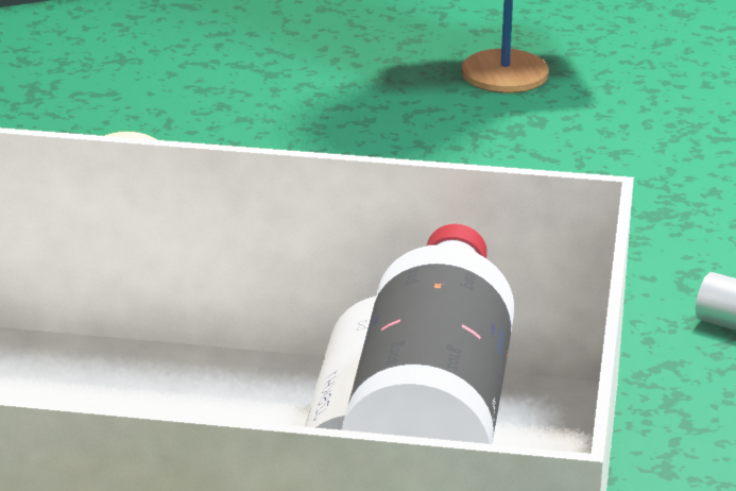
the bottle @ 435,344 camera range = 114.2cm
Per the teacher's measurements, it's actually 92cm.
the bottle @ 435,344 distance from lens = 92cm
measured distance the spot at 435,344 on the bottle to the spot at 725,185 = 37.3cm
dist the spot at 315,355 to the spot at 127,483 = 21.9cm
